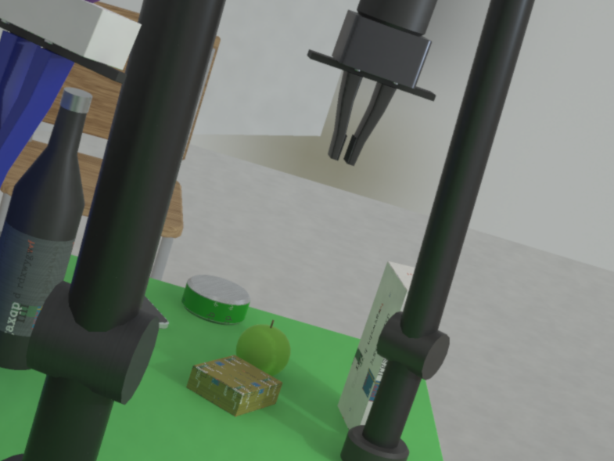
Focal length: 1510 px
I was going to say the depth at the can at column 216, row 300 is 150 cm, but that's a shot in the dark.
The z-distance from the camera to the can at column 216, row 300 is 189.8 cm.
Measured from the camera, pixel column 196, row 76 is 118 cm away.
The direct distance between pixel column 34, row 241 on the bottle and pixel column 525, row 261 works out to 465.3 cm.
